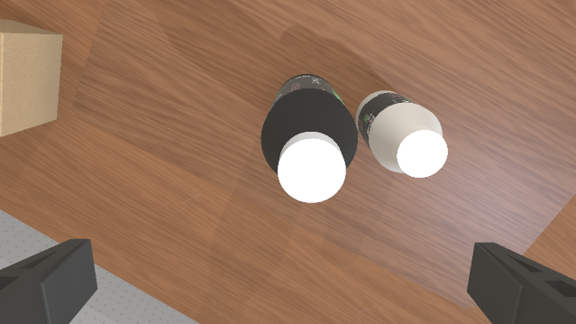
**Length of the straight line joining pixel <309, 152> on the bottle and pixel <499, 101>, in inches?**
9.5 inches.

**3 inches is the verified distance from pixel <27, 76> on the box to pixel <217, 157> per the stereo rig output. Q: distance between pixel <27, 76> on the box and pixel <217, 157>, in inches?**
3 inches.

